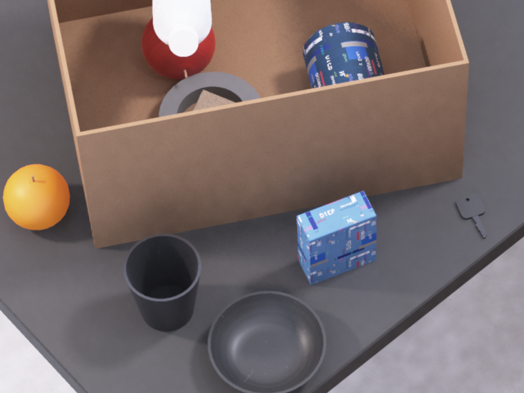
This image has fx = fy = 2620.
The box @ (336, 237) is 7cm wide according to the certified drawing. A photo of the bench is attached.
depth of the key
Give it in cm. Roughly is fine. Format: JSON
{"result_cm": 214}

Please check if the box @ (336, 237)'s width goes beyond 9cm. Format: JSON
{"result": false}

